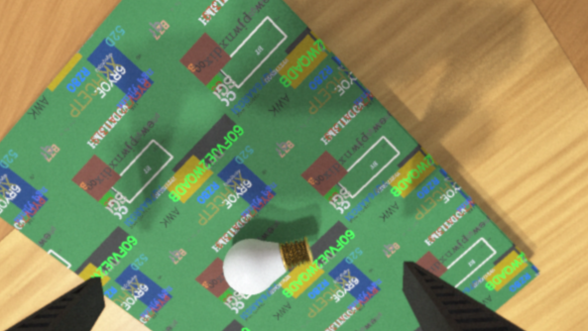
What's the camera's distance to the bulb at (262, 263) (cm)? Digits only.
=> 16.5
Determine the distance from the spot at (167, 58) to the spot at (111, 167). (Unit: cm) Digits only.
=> 5.1
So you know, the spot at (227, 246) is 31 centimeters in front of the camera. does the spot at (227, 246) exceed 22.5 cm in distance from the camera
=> Yes.
